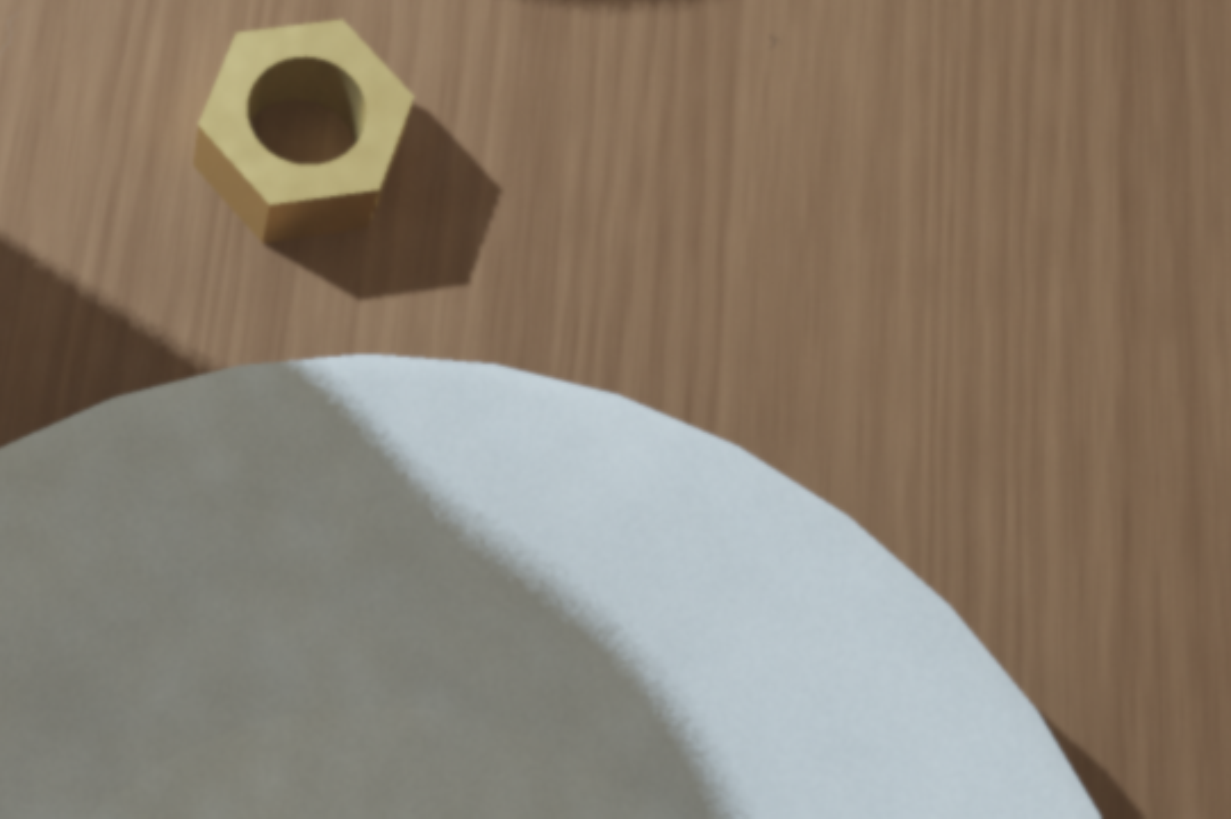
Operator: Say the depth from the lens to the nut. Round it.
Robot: 15 in
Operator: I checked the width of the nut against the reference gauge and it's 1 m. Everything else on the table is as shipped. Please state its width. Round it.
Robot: Roughly 1 in. The 1 m figure must have the wrong number or unit.
